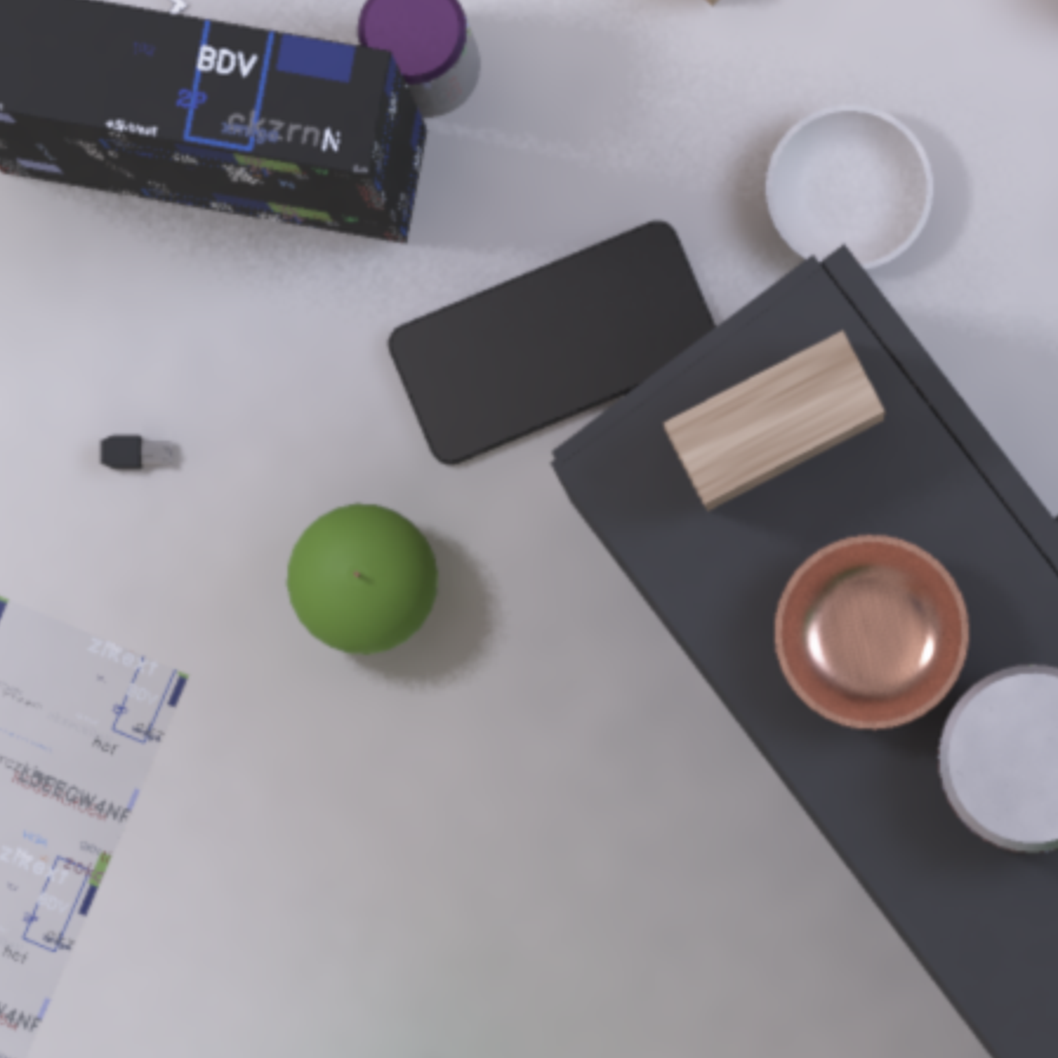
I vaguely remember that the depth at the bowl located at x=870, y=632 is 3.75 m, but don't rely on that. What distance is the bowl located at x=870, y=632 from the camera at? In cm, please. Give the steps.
Real size ≈ 8.7 cm
Edges: (776, 631), (967, 631)
Apparent size = 967 - 776 = 191 px
Focal length ≈ 7060 px
Depth = focal length * real size / apparent size = 7060 * 8.7 / 191 = 321.6 cm
